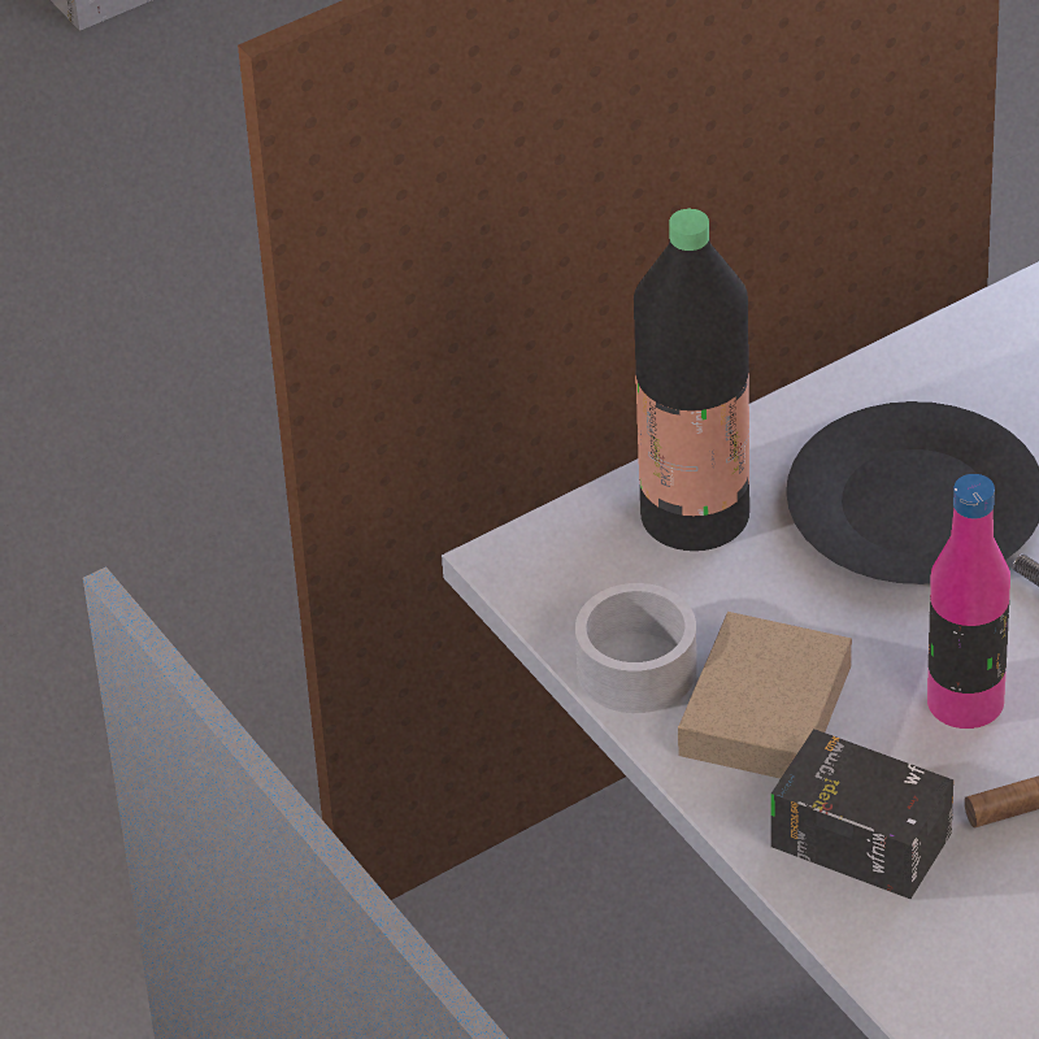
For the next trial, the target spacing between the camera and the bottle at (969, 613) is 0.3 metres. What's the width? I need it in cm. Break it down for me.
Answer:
Depth: about 346.2 cm
Edges: (930, 599), (1007, 602)
Apparent size = sqrt((1007 - 930)^2 + (602 - 599)^2) = 77 px
Focal length: about 4610 px
Real size = depth * apparent size / focal length = 346.2 * 77 / 4610 = 5.8 cm
